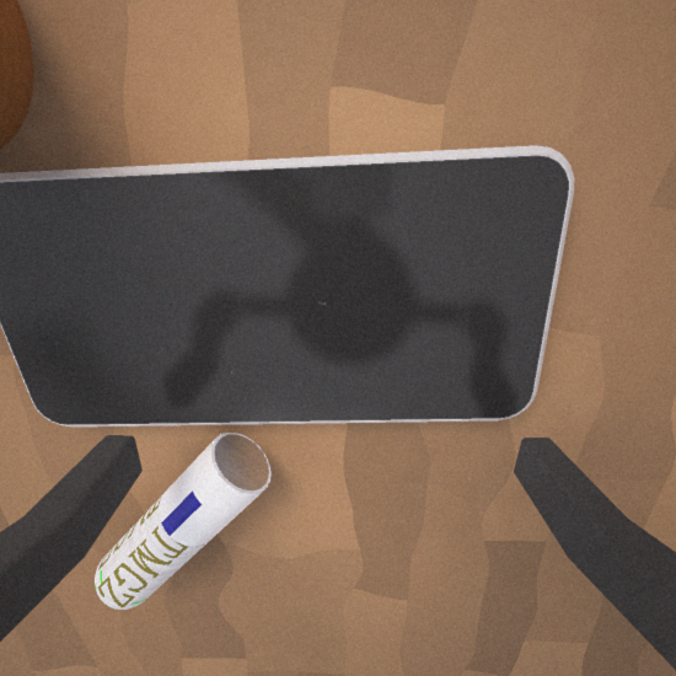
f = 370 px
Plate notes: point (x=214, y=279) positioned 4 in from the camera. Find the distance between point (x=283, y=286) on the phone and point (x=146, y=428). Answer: 3 in
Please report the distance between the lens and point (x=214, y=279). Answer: 4 in
